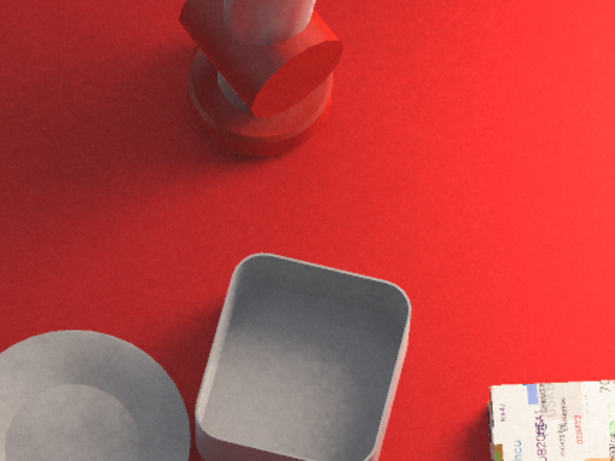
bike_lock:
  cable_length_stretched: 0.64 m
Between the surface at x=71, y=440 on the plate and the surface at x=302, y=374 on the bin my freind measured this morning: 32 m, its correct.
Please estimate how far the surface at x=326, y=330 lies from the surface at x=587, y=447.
0.25 m.

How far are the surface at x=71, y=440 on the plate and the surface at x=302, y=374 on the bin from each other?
Roughly 0.2 m. The 32 m figure must have the wrong number or unit.

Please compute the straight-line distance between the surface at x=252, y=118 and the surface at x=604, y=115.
0.31 m.

